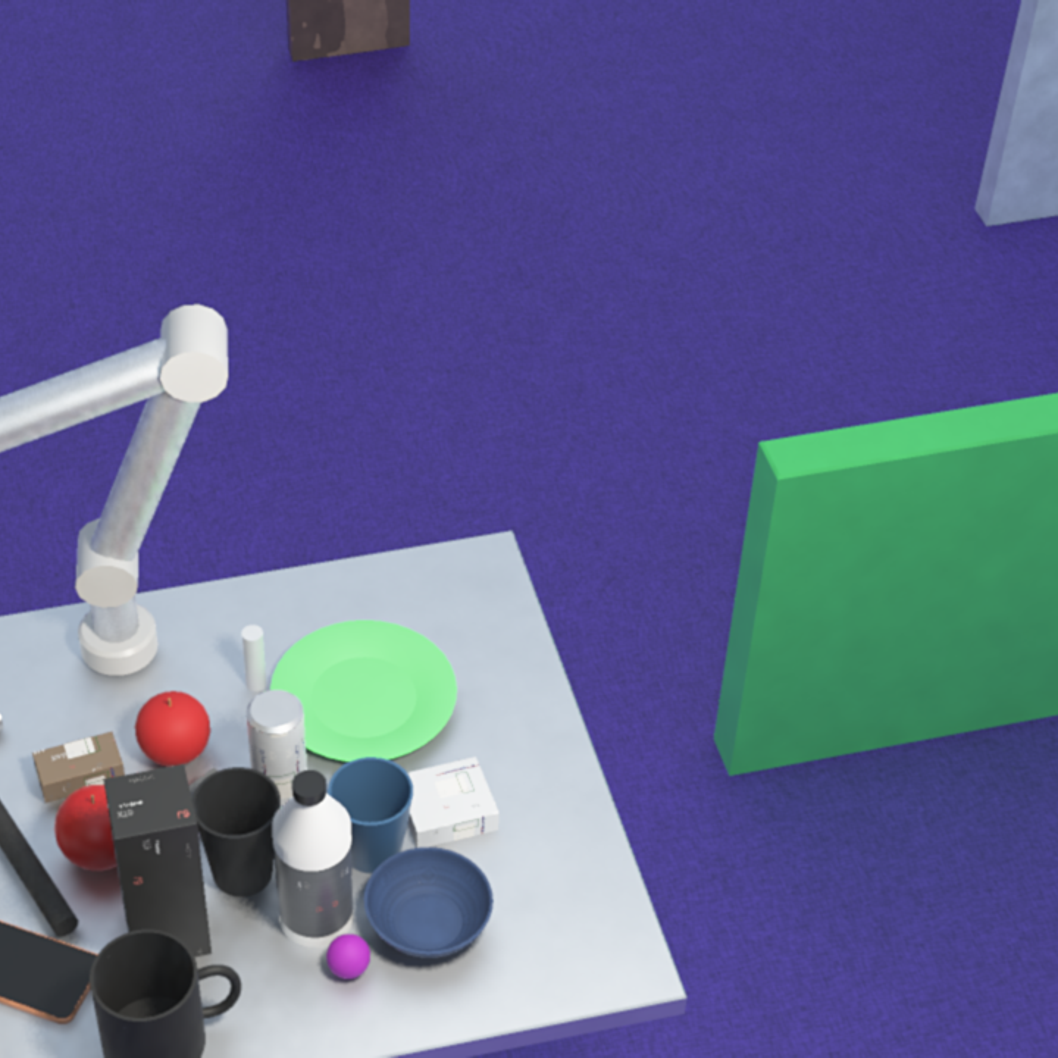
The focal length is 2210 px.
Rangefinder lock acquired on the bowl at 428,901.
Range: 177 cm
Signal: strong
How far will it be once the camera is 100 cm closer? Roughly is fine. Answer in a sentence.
Going by the figure you gave, it's 77 cm.

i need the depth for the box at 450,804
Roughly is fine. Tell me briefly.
181 cm.

